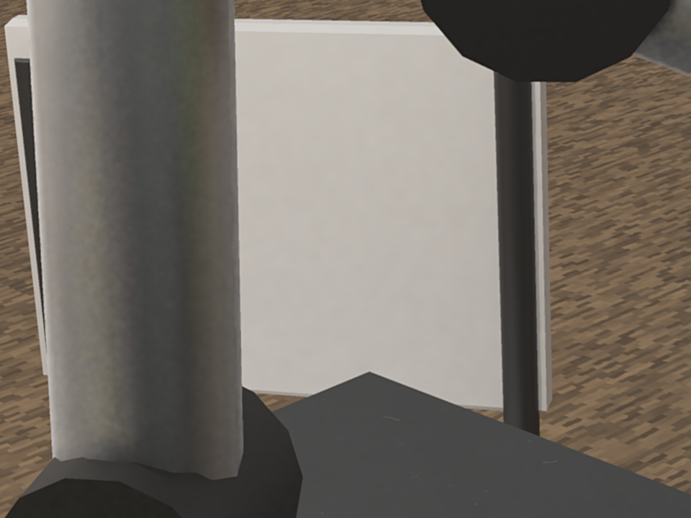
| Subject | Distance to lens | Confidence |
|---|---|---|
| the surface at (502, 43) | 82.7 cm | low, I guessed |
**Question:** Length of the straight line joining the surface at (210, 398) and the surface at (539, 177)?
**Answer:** ~83.9 cm

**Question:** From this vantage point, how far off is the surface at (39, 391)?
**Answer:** ~305.4 cm

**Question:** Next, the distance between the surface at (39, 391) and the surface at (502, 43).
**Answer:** ~245.2 cm

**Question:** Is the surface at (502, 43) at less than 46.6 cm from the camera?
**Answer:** Nope

